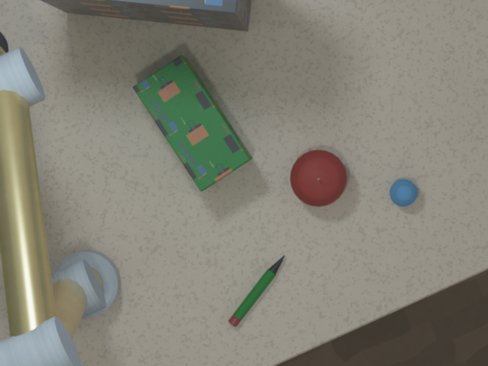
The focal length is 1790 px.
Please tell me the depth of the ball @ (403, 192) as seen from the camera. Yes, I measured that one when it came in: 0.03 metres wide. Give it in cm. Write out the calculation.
True size = 3.0 cm (given)
Opposite edges: (389, 192), (417, 192)
Size in pixels = 417 − 389 = 28 px
Distance from the camera = focal length × true size / size in pixels = 1790 × 3.0 / 28 = 191.8 cm
